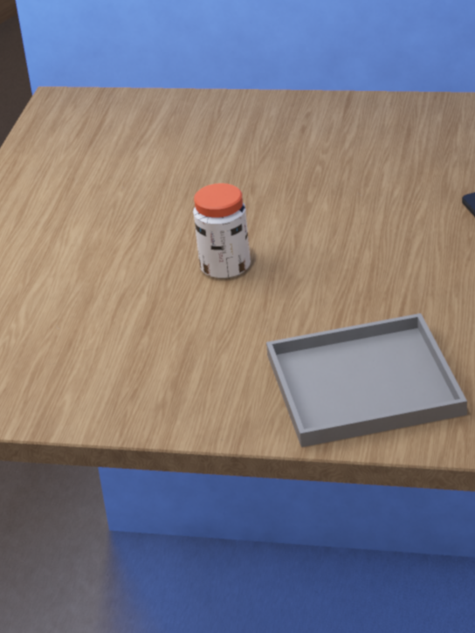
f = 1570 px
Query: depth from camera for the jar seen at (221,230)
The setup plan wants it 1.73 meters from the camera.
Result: Roughly 1.82 meters
